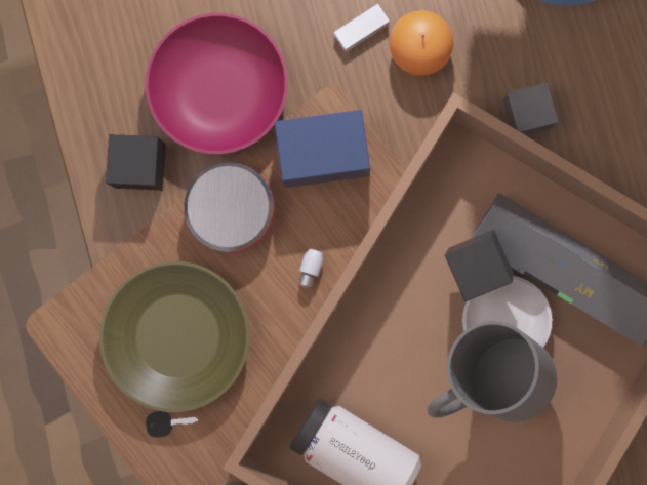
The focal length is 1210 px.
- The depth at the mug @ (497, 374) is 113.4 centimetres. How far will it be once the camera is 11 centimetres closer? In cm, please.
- 102.4 centimetres
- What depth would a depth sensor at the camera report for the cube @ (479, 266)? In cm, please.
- 109 centimetres
